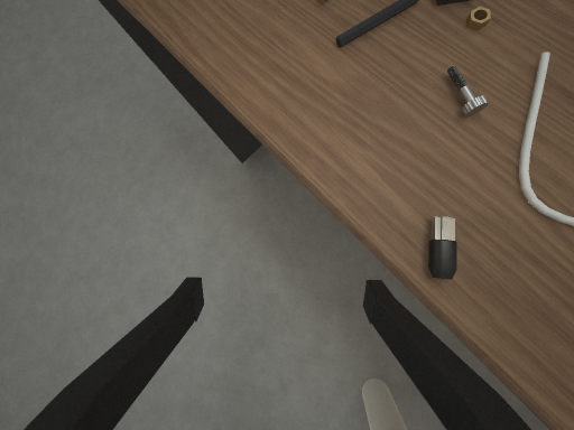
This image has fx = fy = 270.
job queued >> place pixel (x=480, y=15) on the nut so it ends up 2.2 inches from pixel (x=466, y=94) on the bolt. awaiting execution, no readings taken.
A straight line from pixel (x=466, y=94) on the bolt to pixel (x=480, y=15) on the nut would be 2.8 inches long.
